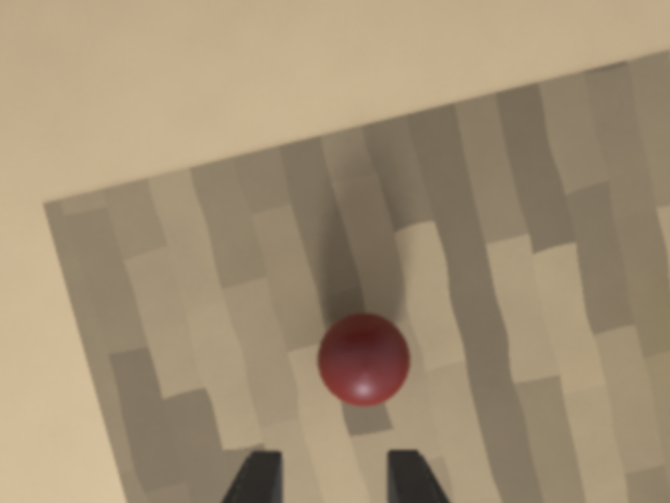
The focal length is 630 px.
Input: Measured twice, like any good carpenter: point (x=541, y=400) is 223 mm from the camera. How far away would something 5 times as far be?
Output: 1115 mm
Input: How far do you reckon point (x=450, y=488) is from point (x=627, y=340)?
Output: 82 mm
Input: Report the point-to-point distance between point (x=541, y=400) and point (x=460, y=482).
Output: 41 mm
